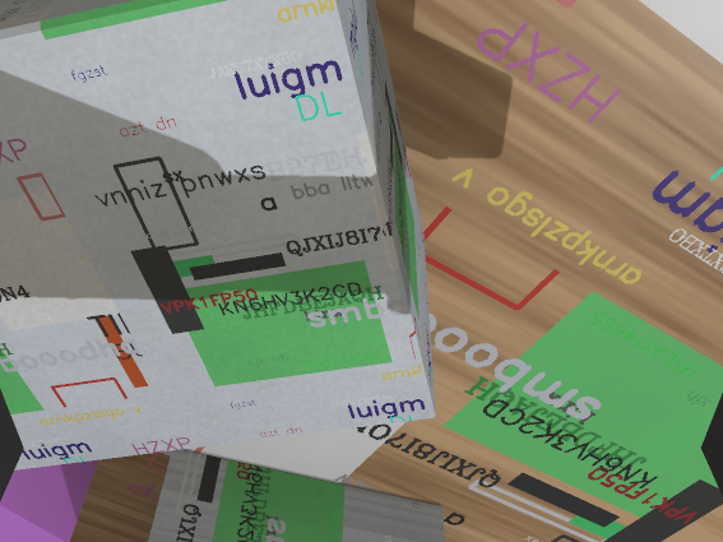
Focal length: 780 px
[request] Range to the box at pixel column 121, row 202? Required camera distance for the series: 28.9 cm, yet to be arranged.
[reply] 10.2 cm
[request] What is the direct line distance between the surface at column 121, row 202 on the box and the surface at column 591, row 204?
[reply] 10.2 cm
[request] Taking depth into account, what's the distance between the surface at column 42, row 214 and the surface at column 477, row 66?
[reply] 8.3 cm
